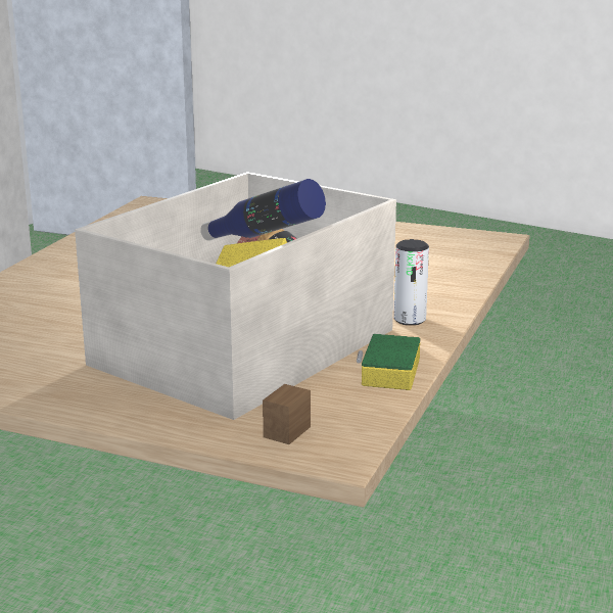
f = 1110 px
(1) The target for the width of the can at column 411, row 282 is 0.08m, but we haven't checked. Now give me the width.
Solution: The can at column 411, row 282: about 0.05m.
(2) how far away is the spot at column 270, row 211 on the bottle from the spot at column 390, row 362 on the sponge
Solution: About 0.29m apart.
